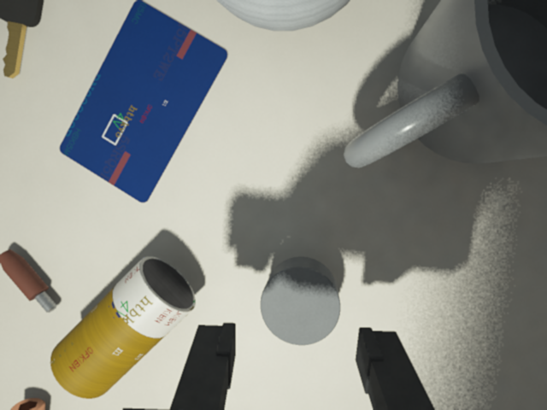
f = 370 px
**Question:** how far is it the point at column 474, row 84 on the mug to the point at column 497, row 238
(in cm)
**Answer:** 9.7

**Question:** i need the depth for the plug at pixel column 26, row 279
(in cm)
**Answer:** 18.5

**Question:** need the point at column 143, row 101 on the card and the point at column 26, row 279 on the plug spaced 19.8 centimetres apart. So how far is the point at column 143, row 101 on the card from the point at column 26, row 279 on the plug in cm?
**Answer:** 10.7

